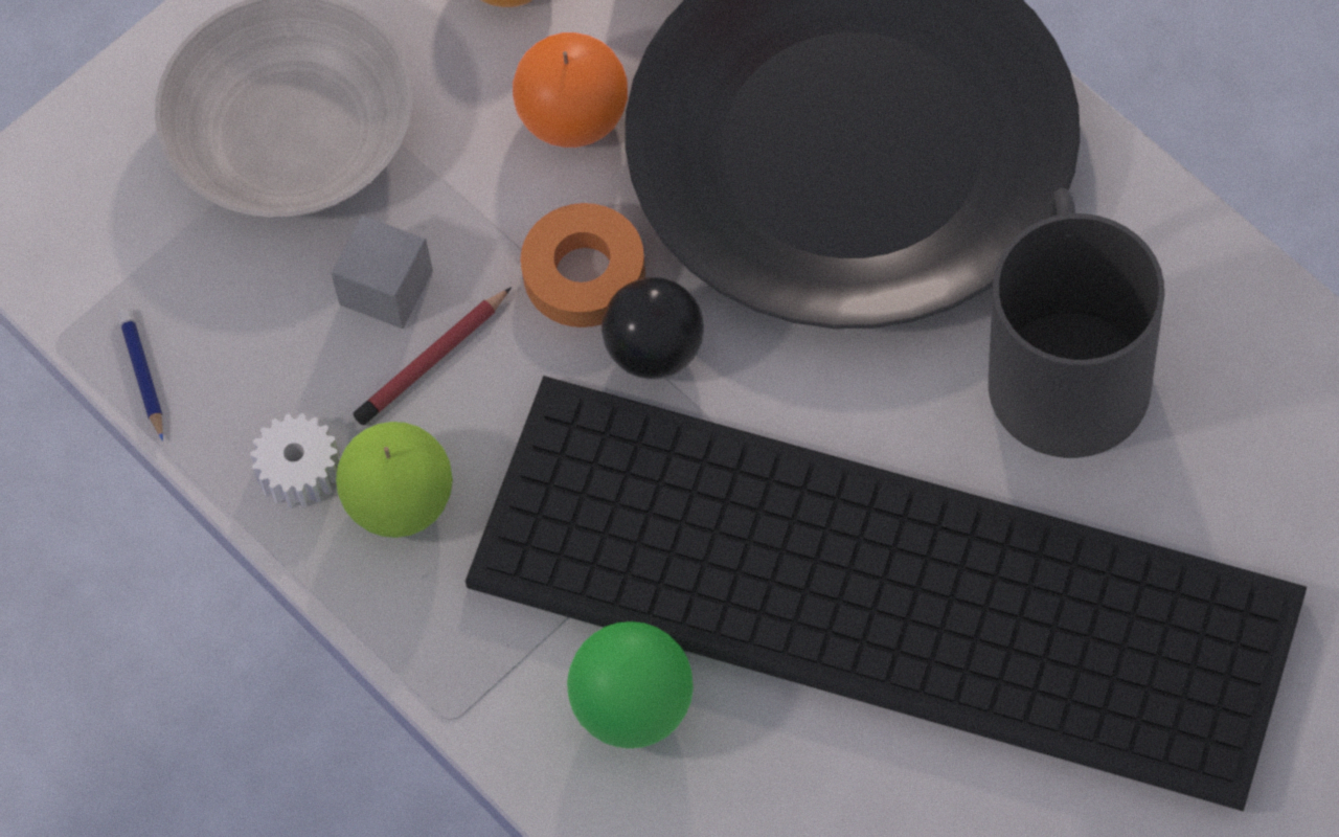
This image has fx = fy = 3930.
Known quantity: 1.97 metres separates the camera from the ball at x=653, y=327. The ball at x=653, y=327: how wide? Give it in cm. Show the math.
Depth ≈ 197.0 cm (from the question)
Endpoints: (602, 328), (703, 328)
Size in the image = 703 - 602 = 101 px
True size = depth * size in the image / focal length = 197.0 * 101 / 3930 = 5.1 cm
